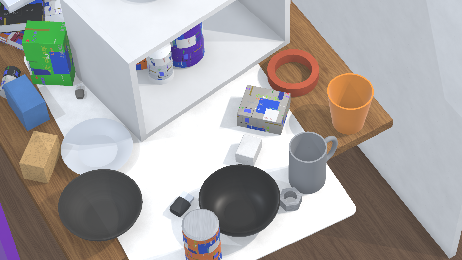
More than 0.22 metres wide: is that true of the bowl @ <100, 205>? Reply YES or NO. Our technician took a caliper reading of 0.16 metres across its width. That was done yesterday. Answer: NO
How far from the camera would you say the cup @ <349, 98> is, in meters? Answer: 2.41 metres.
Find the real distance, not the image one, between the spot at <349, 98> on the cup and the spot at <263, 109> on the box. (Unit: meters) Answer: 0.18 metres
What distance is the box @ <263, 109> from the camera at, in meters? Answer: Depth: 2.39 metres.
